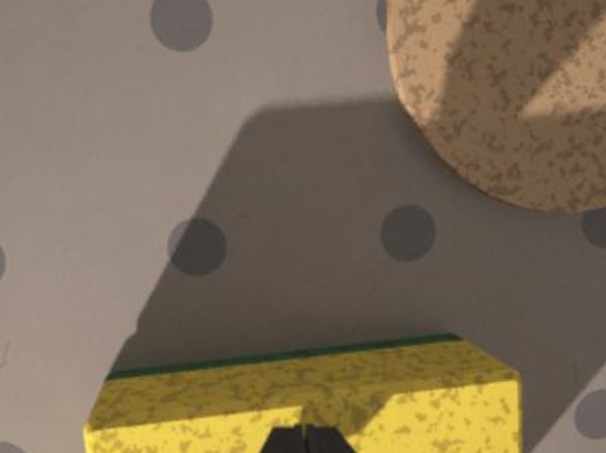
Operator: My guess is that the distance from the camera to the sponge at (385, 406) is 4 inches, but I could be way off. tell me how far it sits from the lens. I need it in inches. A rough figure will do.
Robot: 5
